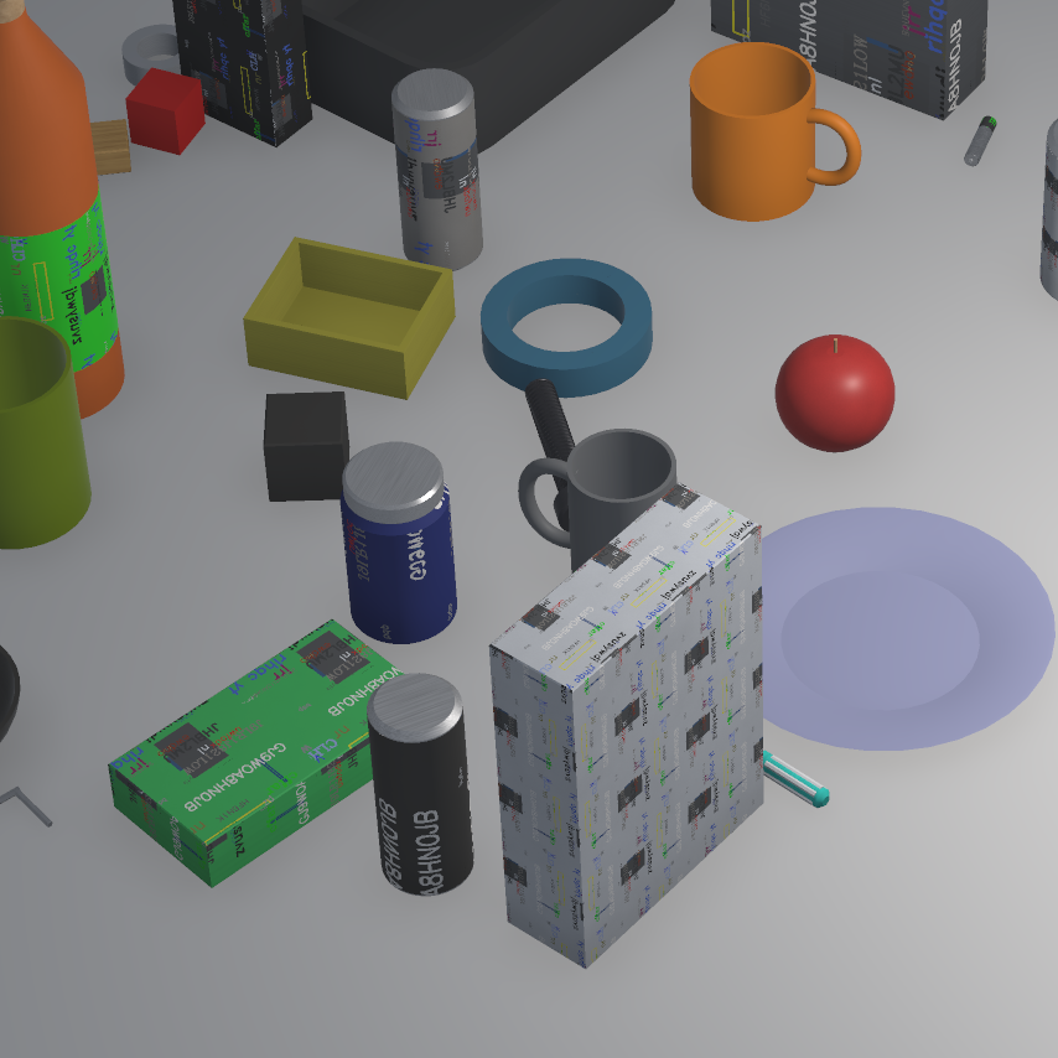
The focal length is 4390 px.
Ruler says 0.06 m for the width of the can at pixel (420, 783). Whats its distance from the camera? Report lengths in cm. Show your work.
Physical size = 6.0 cm (your figure)
Endpoints: (374, 788), (468, 780)
Apparent size = sqrt((468 - 374)^2 + (788 - 780)^2) = 94 px
Depth = focal length * physical size / apparent size = 4390 * 6.0 / 94 = 280.2 cm
